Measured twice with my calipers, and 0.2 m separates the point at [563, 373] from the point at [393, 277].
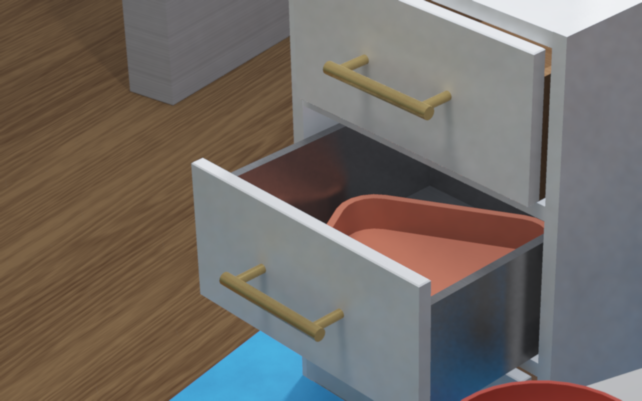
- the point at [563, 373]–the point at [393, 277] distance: 0.2 m
